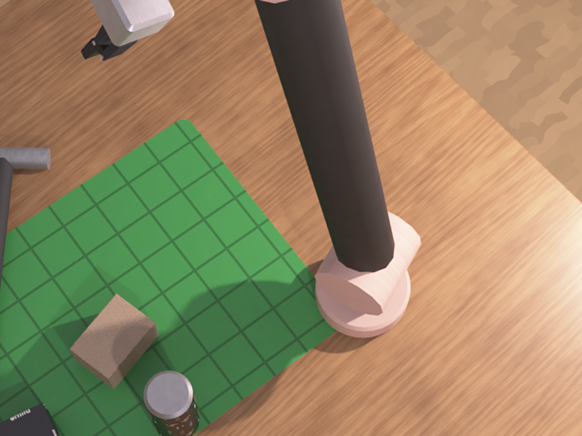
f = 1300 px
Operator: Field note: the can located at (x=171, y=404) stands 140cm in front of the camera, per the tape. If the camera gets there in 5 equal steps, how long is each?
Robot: It works out to 28cm.
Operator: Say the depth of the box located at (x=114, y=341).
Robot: It's 150.9cm away.
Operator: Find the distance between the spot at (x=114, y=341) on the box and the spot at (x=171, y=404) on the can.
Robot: I get 14.5cm.
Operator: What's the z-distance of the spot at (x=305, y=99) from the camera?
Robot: That's 110.7cm.
